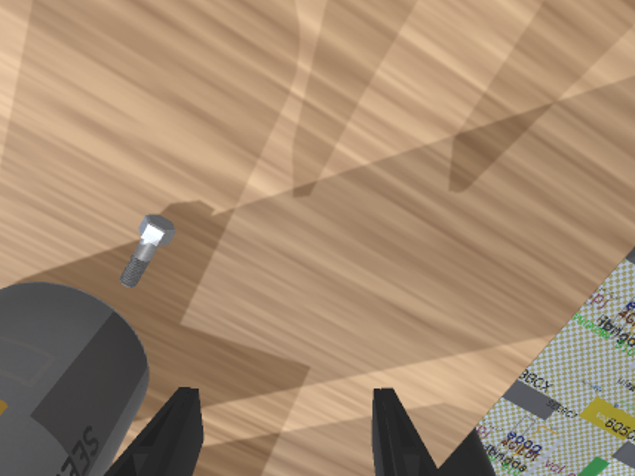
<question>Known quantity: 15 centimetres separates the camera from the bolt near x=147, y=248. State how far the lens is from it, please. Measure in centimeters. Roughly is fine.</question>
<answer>The camera is 15 centimetres from the bolt near x=147, y=248.</answer>
